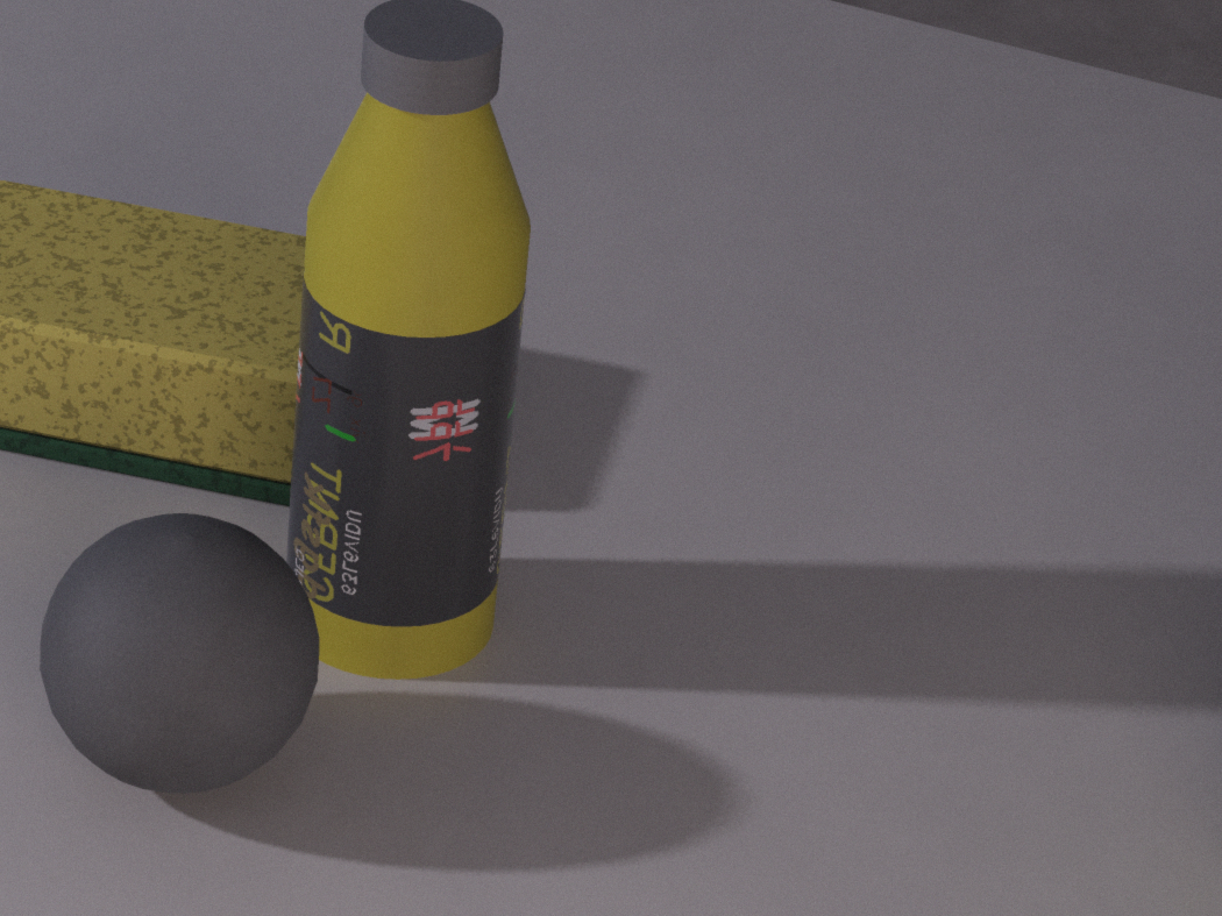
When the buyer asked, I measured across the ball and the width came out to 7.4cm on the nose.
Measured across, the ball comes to 7.4cm.
